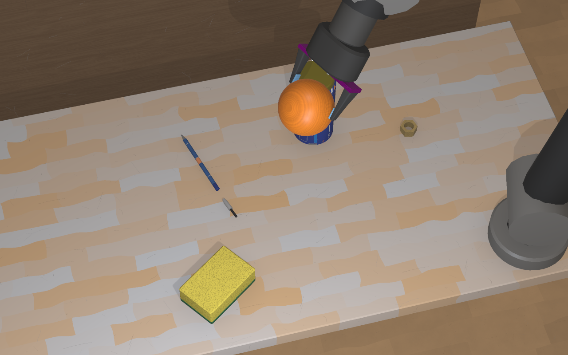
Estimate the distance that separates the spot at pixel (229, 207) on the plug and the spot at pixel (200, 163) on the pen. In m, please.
~0.1 m
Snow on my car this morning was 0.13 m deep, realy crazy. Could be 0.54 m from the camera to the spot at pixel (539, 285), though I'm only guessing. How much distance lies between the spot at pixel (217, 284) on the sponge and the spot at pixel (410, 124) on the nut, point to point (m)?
~0.46 m
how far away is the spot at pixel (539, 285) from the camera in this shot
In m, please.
~2.72 m
